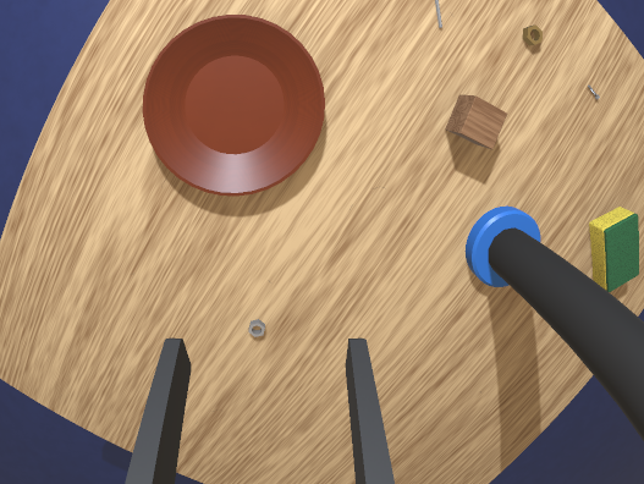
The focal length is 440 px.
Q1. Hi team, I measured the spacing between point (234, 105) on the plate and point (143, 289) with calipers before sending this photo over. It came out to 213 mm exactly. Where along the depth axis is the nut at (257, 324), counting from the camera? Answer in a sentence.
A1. Along the camera's viewing axis, the nut at (257, 324) is 452 mm out.

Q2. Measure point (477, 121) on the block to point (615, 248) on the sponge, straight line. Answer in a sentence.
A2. A straight line from point (477, 121) on the block to point (615, 248) on the sponge would be 255 mm long.

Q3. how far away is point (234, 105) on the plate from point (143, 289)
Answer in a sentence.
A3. Point (234, 105) on the plate and point (143, 289) are 213 mm apart.

